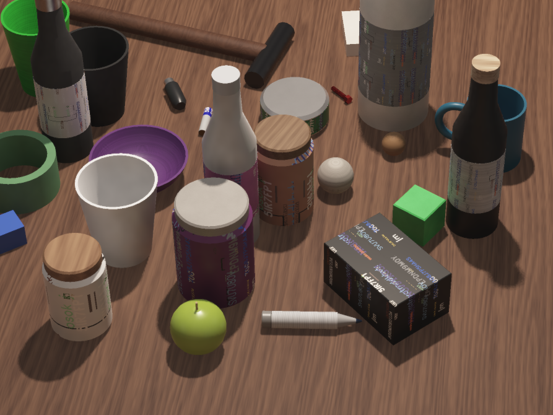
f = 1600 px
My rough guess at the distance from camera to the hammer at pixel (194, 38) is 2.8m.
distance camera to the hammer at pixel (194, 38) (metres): 2.1
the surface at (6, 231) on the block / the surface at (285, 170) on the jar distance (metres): 0.3
